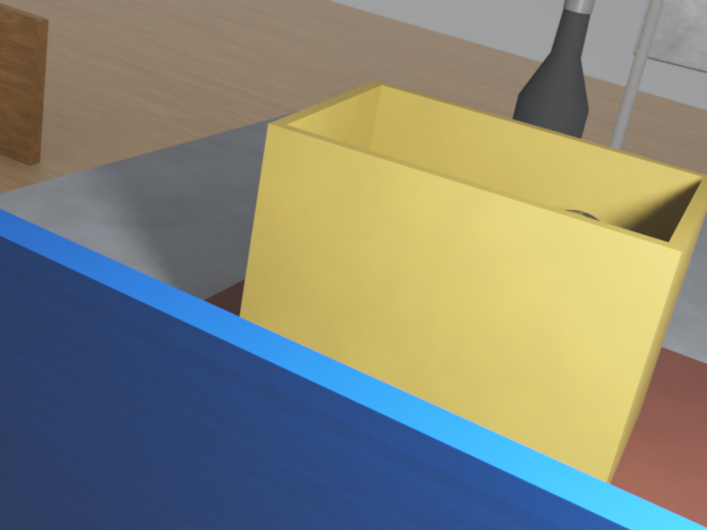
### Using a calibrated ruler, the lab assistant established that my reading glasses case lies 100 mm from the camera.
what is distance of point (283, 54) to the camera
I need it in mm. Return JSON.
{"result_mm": 4717}

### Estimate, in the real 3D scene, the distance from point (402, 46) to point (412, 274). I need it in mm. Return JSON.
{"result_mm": 4667}

